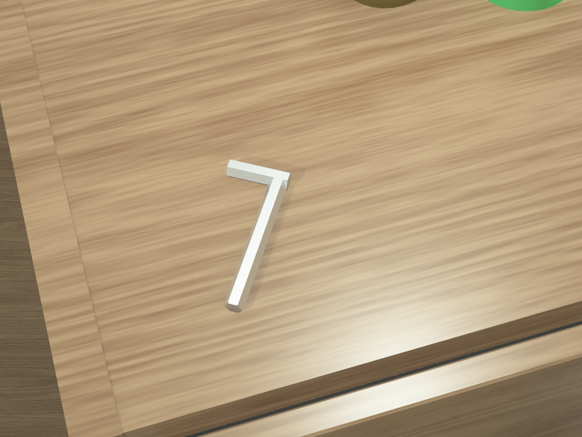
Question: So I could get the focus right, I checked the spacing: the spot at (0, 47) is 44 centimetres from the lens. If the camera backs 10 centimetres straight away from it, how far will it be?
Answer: That comes to 54 centimetres.

